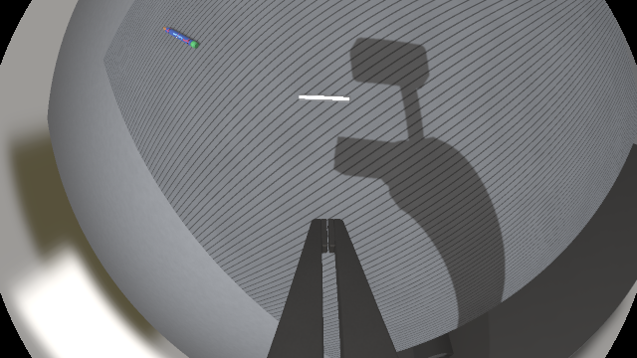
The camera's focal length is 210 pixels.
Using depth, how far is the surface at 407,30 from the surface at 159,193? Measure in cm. Roughly 153.6 cm.
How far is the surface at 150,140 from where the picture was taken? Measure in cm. 24.3 cm.
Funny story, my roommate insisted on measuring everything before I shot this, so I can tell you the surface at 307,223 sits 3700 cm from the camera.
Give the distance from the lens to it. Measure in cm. I think there's been a mix-up: it looks like 23.3 cm, not 3700 cm.
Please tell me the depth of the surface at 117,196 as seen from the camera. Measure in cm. The depth is 129.3 cm.
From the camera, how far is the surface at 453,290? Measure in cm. About 23 cm.
